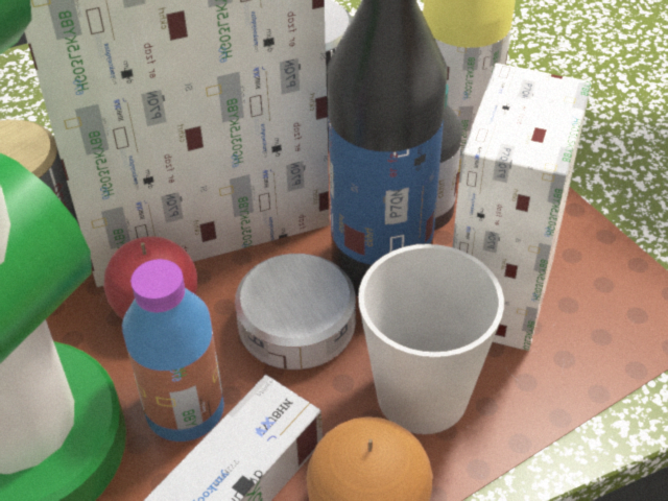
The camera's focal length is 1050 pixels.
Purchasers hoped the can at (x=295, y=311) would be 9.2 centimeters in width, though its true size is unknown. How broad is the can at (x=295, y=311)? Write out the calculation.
Depth ≈ 72.9 cm
Edges: (236, 311), (354, 311)
Size in the image = 354 - 236 = 118 px
True size = depth × size in the image / focal length = 72.9 × 118 / 1050 = 8.2 cm
